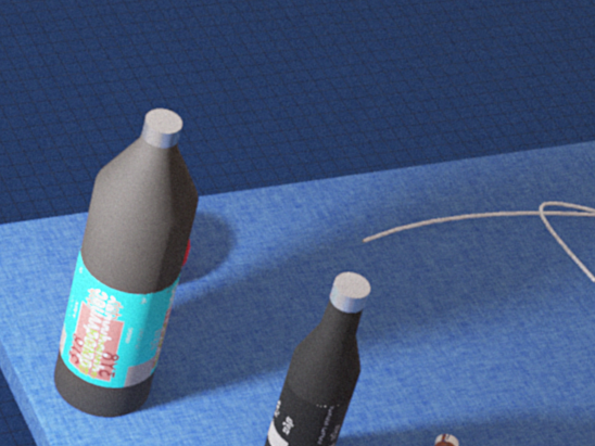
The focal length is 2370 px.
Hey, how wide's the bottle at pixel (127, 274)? Something like 0.09 m.
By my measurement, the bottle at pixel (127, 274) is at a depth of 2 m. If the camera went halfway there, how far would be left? That would be 1 m.
